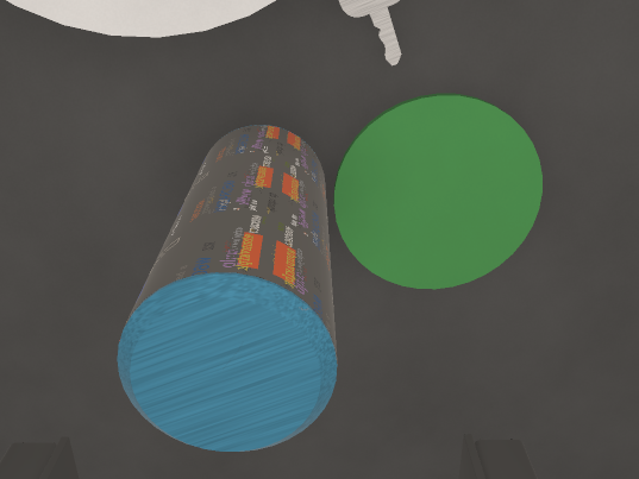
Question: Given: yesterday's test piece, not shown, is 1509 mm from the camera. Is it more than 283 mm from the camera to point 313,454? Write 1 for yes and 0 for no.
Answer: 1

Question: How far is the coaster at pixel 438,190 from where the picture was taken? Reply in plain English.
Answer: The camera sees the coaster at pixel 438,190 at a depth of 266 mm.

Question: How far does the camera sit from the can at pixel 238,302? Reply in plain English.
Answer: The distance between the lens and the can at pixel 238,302 is 137 mm.

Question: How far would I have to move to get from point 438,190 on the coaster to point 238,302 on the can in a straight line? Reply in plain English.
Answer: The 3D distance between point 438,190 on the coaster and point 238,302 on the can comes to 150 mm.

